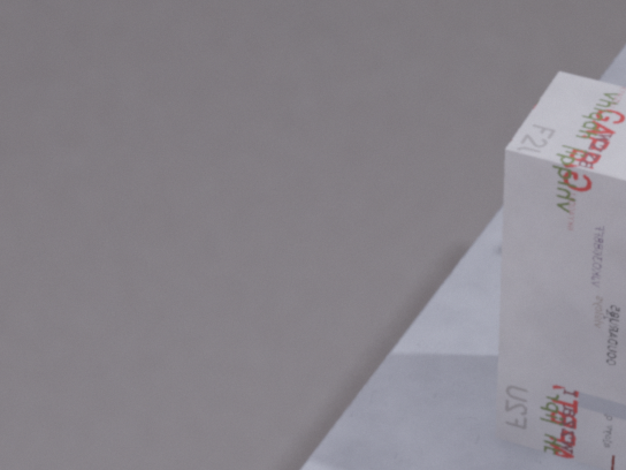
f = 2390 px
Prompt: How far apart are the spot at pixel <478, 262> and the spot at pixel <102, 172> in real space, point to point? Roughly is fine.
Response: Estimated: 127 cm.

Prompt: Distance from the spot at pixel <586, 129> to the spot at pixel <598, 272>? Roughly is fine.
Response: Approximately 7 cm.

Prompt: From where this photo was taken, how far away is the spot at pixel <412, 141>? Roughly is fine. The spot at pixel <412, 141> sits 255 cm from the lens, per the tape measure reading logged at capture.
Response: 255 cm from the camera.

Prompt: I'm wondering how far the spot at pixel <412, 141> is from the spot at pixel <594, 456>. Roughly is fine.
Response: Straight line: 141 cm.

